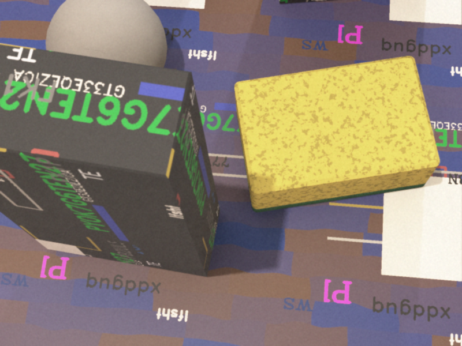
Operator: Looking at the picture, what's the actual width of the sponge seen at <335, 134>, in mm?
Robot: 99 mm.
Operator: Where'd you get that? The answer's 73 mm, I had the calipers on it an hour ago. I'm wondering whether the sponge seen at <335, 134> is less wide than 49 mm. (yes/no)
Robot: No.
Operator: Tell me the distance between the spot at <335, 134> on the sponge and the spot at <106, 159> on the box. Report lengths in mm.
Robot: 131 mm.
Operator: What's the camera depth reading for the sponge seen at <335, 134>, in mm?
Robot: 291 mm.
